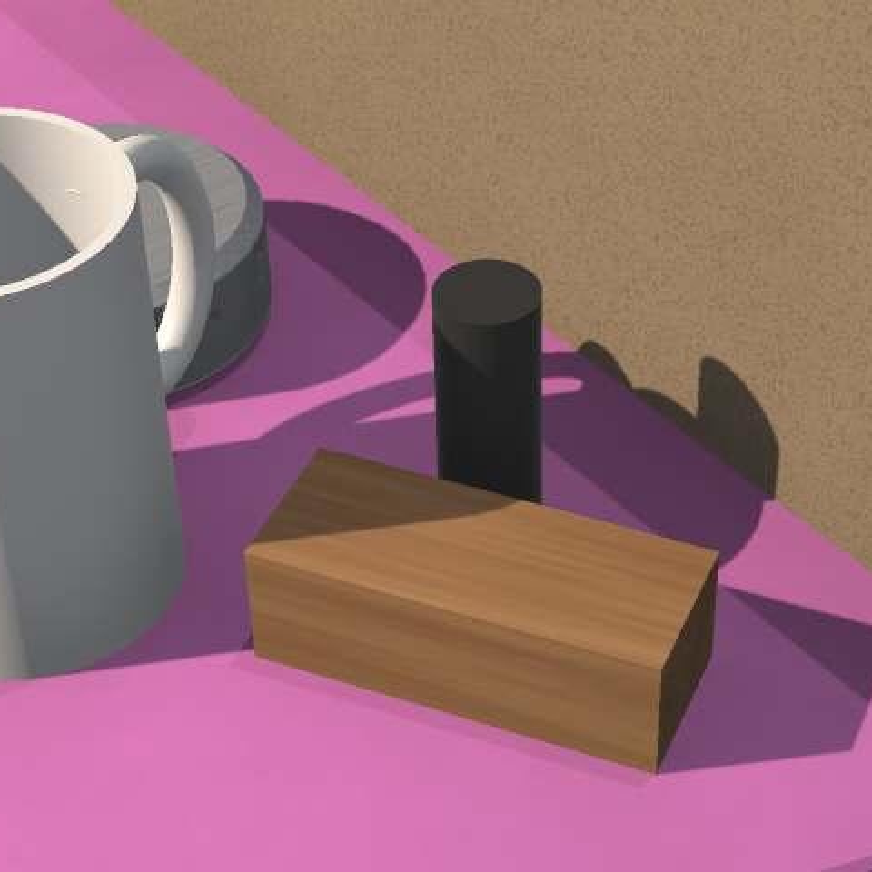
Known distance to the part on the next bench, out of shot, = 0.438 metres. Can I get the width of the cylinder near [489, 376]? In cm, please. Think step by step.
Distance ≈ 51.4 cm
Opposite edges: (435, 382), (542, 382)
Size in pixels = 542 − 435 = 107 px
Focal length ≈ 2310 px
Real size = distance × size in pixels ÷ focal length = 51.4 × 107 ÷ 2310 = 2.4 cm
